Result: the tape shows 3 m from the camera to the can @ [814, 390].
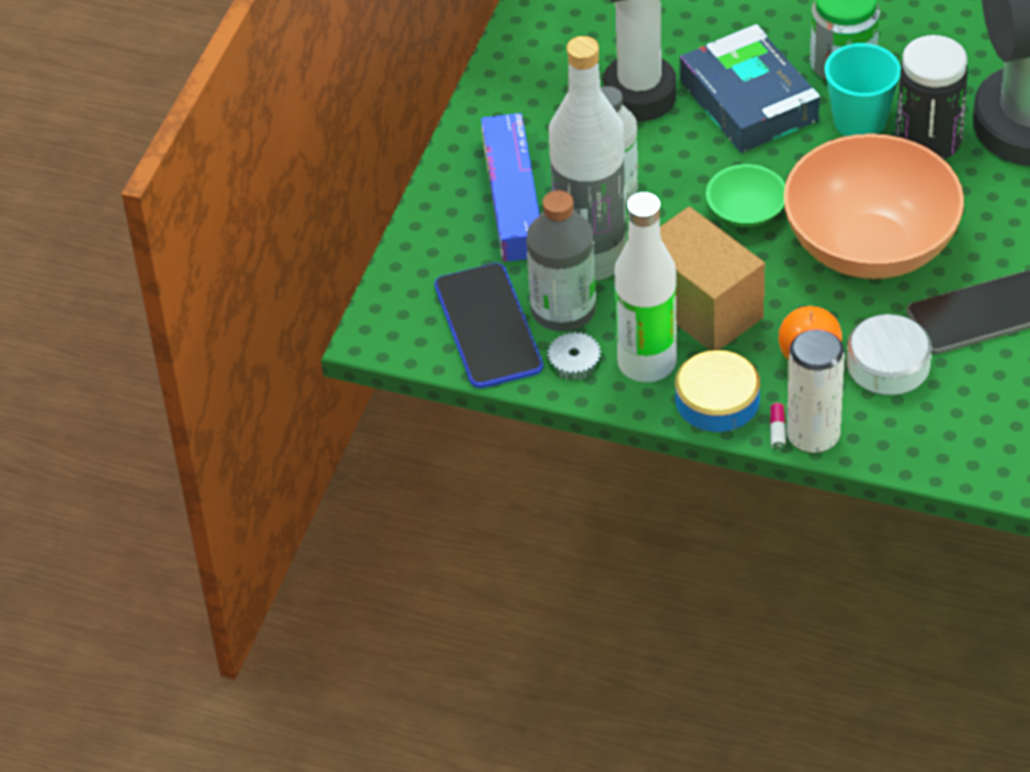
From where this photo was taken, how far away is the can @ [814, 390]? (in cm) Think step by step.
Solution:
Depth ≈ 300.0 cm (from the question)
No estimate is needed, so the answer is 300.0 cm.
